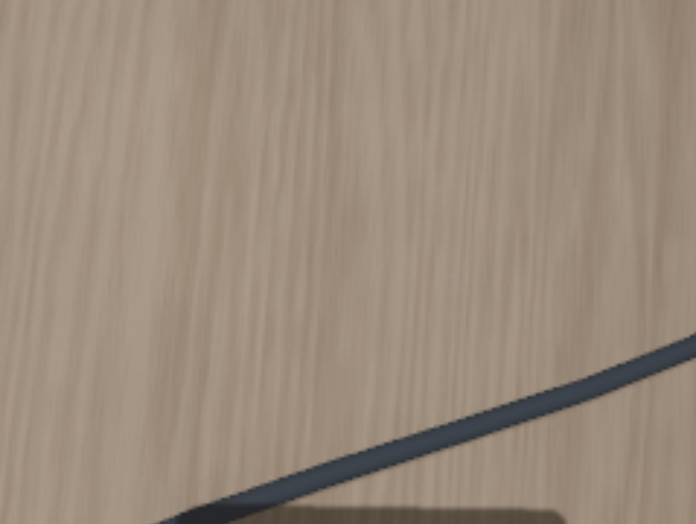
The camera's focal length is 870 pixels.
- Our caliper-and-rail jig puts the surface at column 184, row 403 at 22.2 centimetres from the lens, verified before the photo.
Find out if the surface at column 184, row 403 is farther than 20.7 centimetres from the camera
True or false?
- true
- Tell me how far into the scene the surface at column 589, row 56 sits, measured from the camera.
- around 26 centimetres
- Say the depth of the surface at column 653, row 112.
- around 26.1 centimetres
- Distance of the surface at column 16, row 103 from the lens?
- around 22.9 centimetres
